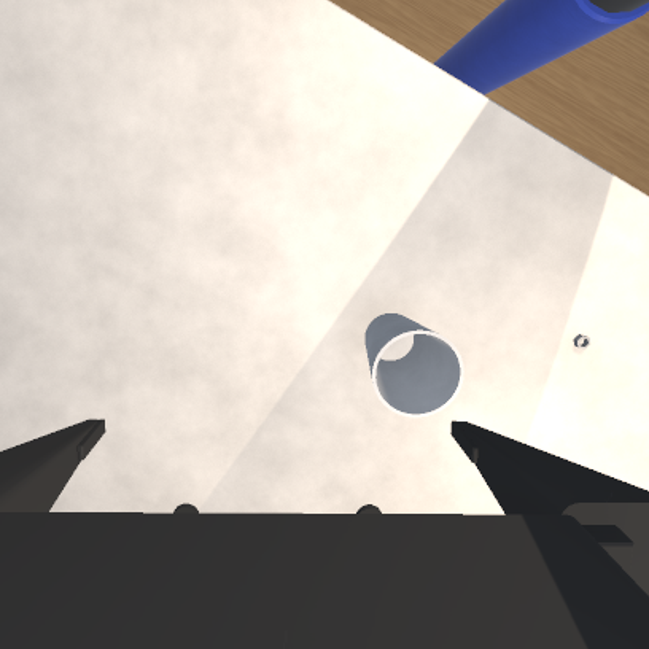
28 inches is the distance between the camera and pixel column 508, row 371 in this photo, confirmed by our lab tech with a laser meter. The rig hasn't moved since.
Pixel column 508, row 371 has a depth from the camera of 28 inches.
